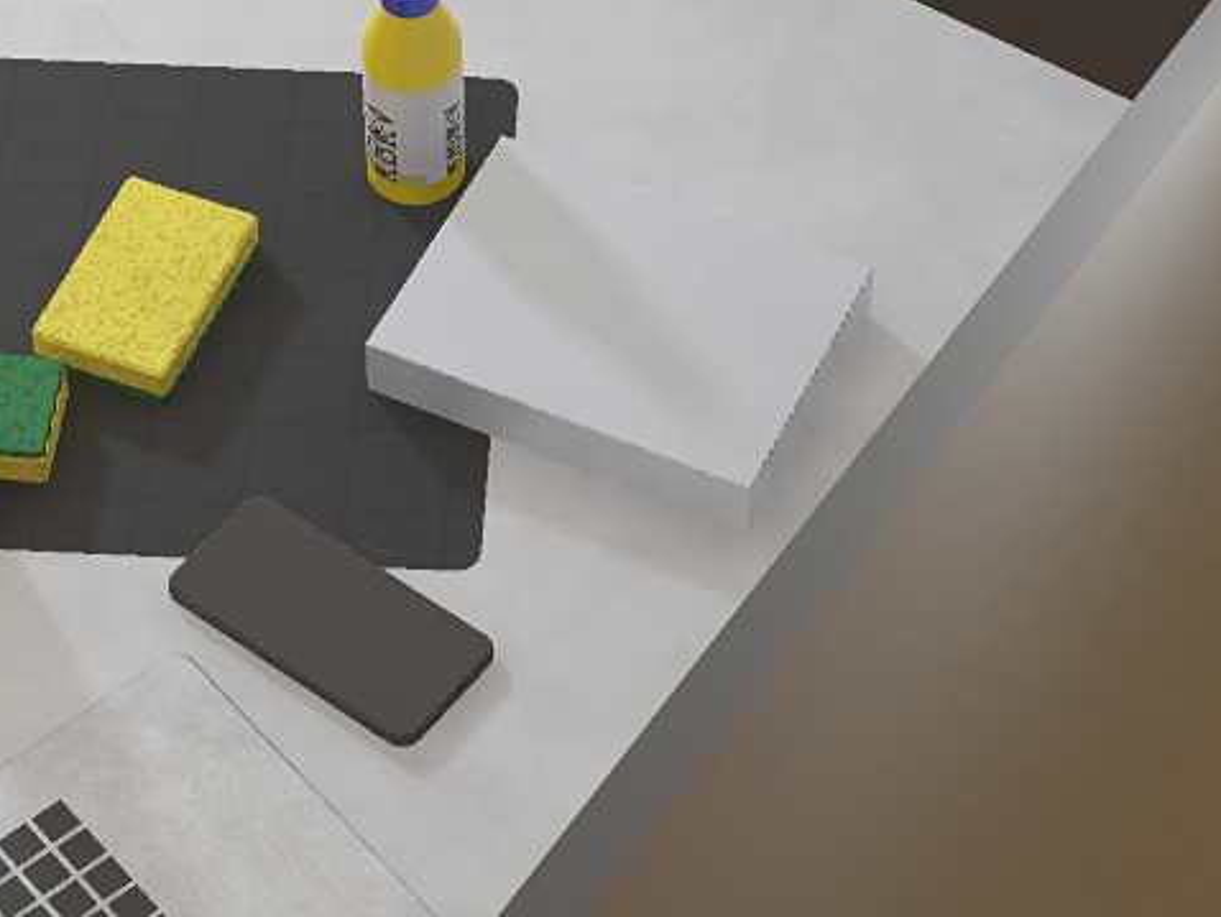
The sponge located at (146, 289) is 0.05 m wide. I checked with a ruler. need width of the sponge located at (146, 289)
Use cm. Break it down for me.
Real span ≈ 5.0 cm (from the question)
So the width is 5.0 cm.
